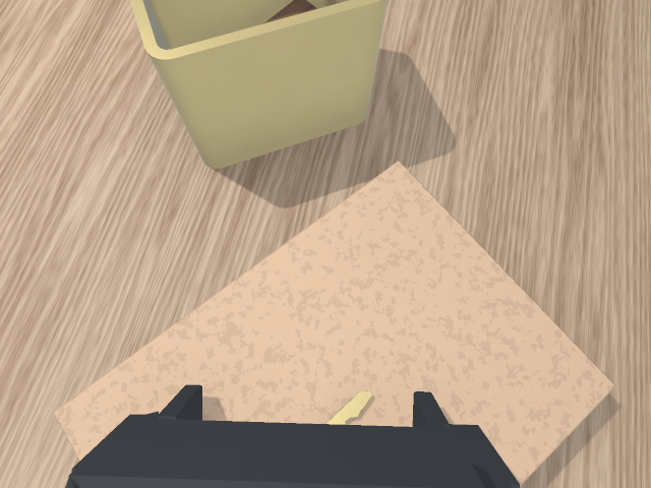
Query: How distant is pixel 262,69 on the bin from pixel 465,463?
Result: approximately 16.4 centimeters
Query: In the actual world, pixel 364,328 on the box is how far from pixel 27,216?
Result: approximately 19.3 centimeters
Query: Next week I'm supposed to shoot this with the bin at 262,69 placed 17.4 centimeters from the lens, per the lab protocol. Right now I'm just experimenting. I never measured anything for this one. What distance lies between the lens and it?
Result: approximately 17.9 centimeters
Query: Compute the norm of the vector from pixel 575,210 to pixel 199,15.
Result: approximately 23.2 centimeters
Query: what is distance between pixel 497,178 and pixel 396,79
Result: approximately 8.9 centimeters
